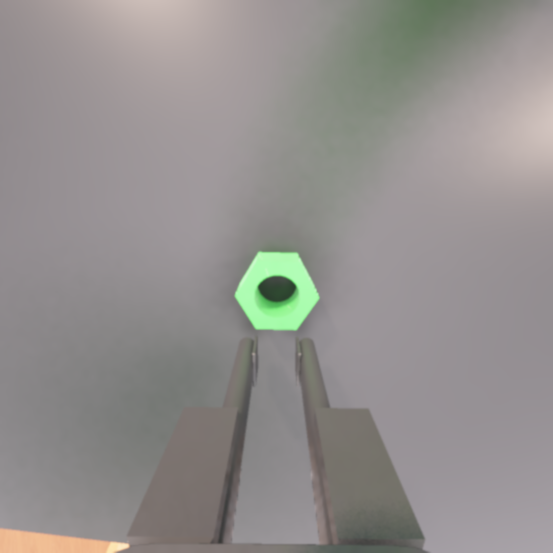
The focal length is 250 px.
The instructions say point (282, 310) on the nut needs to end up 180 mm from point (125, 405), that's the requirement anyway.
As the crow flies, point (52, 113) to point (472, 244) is 234 mm.
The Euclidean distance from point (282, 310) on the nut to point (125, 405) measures 139 mm.
